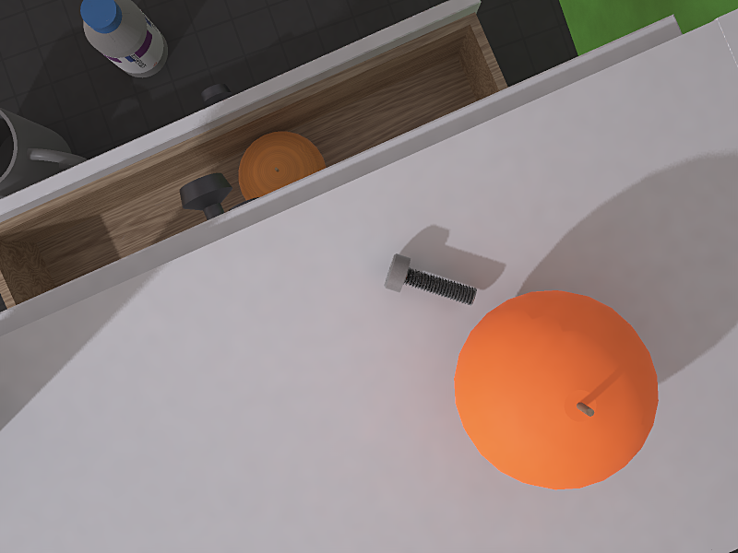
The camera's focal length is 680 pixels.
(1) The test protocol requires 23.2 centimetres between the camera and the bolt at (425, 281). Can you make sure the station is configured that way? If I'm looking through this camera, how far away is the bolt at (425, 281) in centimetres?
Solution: About 28 centimetres.
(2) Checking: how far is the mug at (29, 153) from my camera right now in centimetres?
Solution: About 58.4 centimetres.
